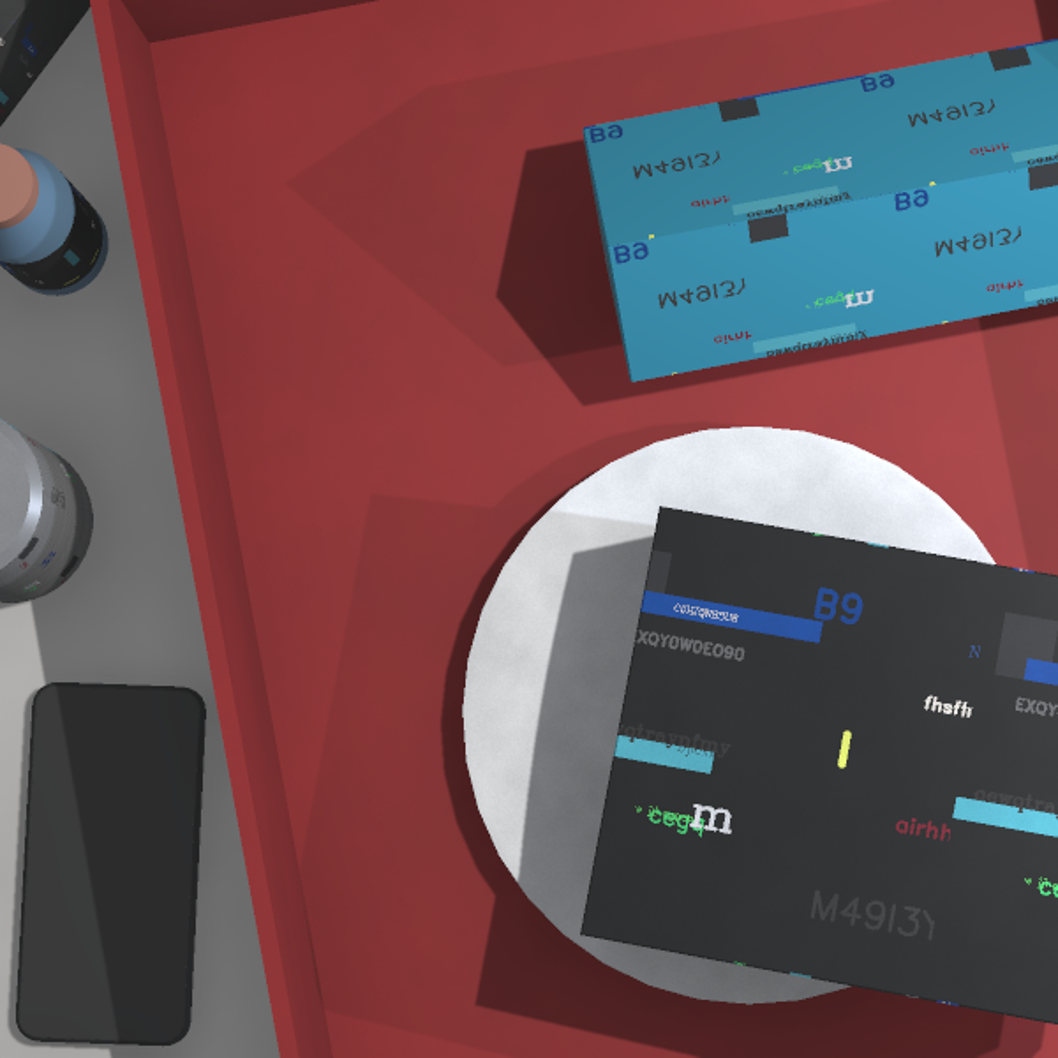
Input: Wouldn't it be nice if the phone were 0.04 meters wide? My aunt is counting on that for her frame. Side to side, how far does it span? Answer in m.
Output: It's about 0.07 meters across.
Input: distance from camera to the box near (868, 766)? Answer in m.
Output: The box near (868, 766) sits about 1.3 meters away.
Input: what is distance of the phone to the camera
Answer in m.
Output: Depth: 1.39 meters.
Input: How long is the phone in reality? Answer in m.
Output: About 0.14 meters, I think.
